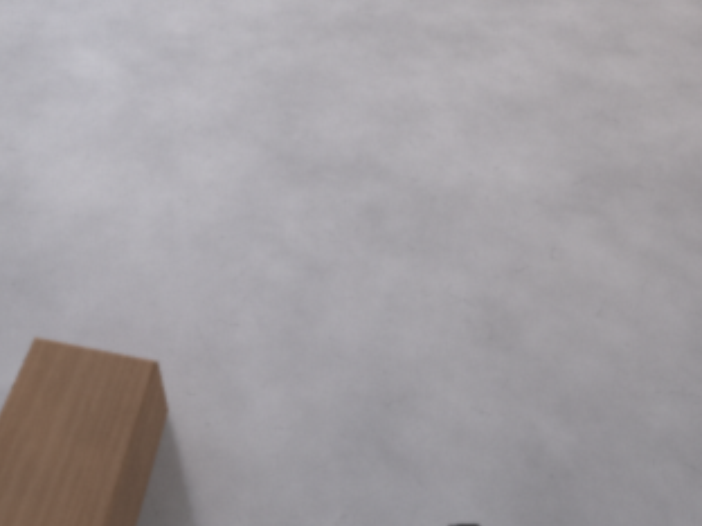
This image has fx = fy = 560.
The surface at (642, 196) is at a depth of 400 mm.
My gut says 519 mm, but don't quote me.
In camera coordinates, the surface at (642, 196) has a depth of 400 mm.
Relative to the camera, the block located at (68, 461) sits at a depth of 179 mm.
